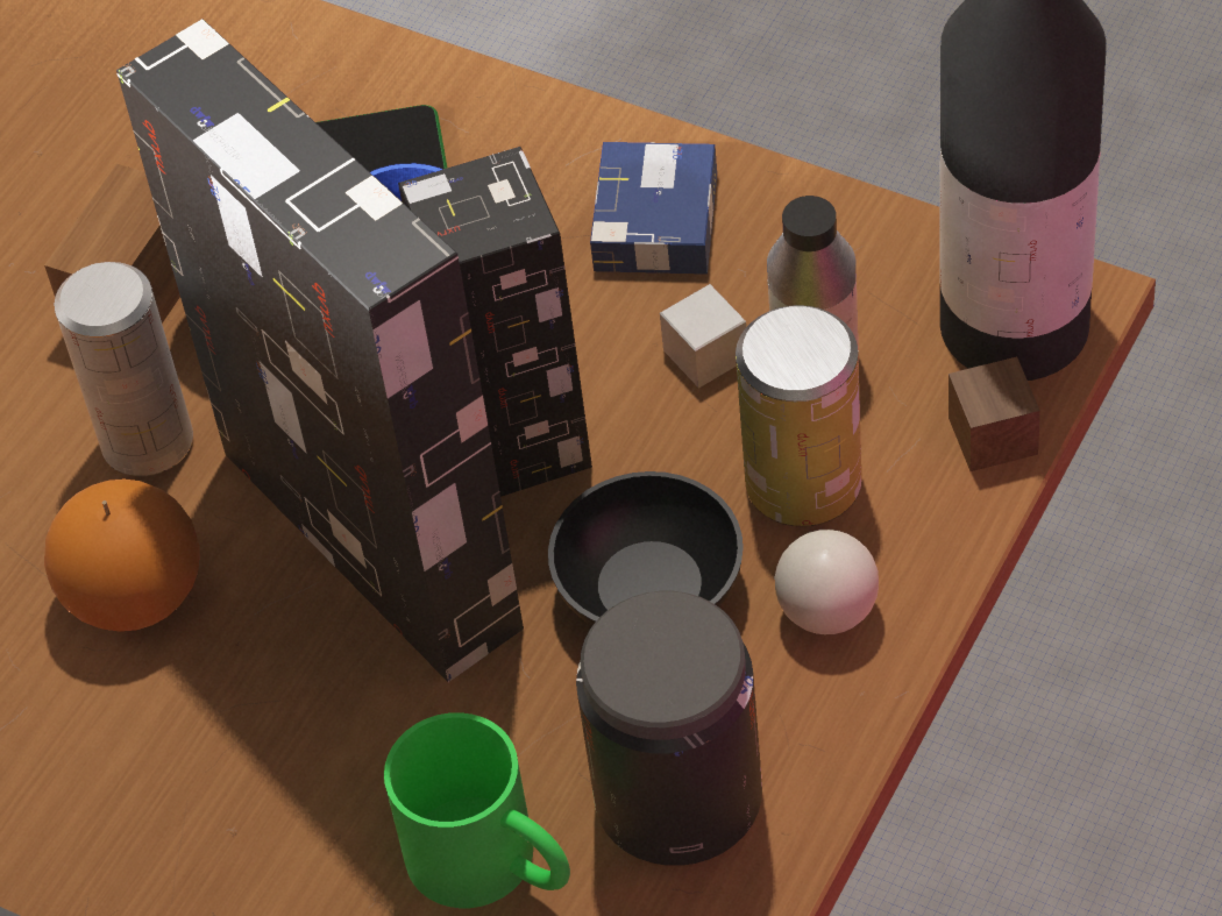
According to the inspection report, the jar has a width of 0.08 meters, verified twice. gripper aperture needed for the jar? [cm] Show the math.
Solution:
Physical size: about 8.0 cm, as given
There's nothing to calculate: the width is 8.0 cm.
